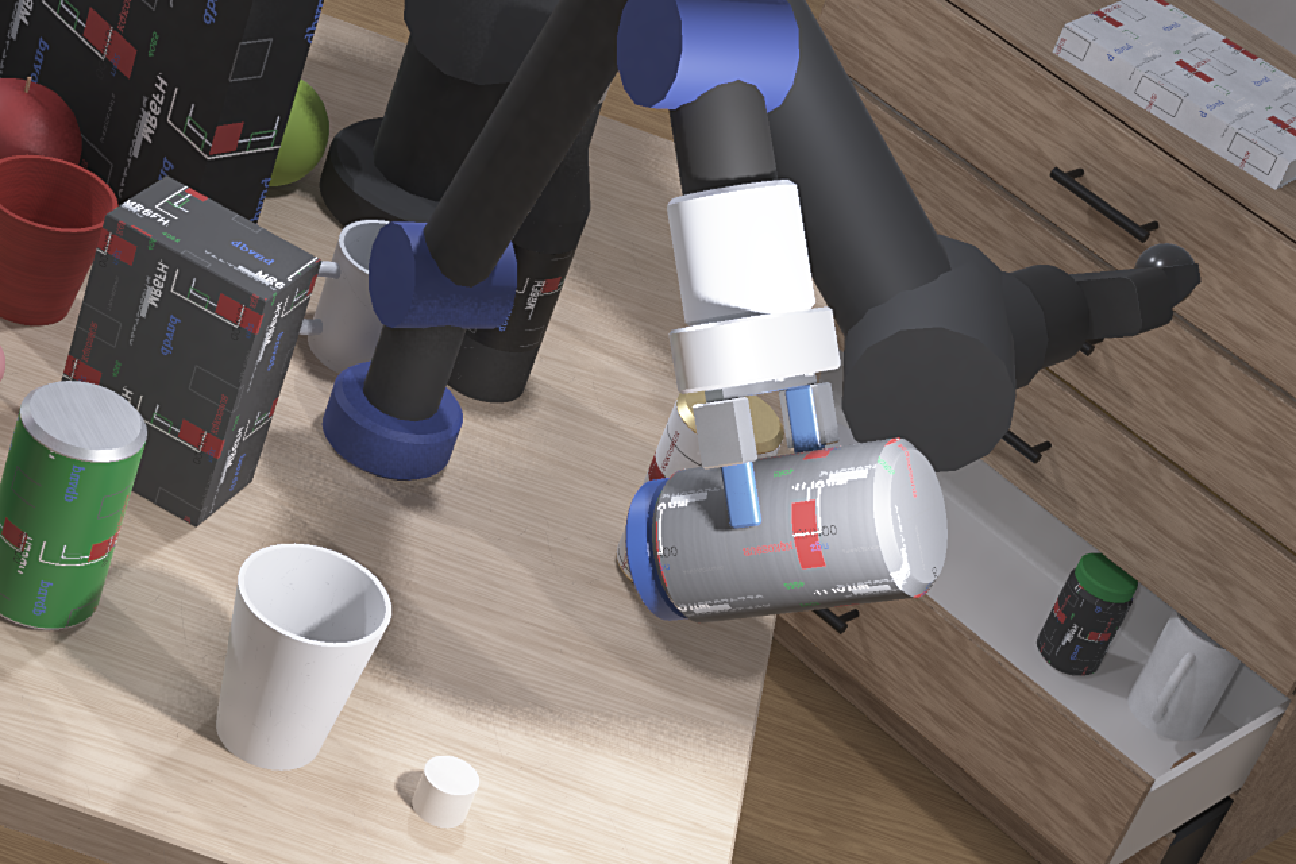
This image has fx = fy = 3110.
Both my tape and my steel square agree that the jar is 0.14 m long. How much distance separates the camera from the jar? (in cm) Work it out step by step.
True size ≈ 14.0 cm (from the question)
Endpoints: (626, 552), (945, 513)
Size in pixels = √((945 − 626)² + (552 − 513)²) = 321 px
Distance from the camera = focal length × true size ÷ size in pixels = 3110 × 14.0 ÷ 321 = 135.6 cm
